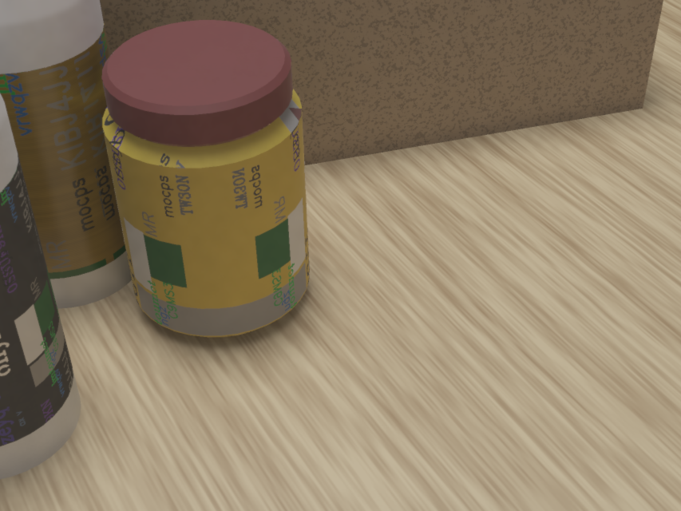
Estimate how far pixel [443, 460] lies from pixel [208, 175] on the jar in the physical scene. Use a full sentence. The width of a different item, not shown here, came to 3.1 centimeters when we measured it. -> A string stretched from pixel [208, 175] on the jar to pixel [443, 460] would measure 12 centimeters.
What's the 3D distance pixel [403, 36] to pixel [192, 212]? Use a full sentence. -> In the real scene, pixel [403, 36] and pixel [192, 212] are separated by 15.1 centimeters, point to point.
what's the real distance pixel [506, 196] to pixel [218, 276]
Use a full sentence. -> The 3D distance between pixel [506, 196] and pixel [218, 276] comes to 15.1 centimeters.
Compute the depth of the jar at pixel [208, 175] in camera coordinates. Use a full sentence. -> The distance from the camera to the jar at pixel [208, 175] is 33.2 centimeters.
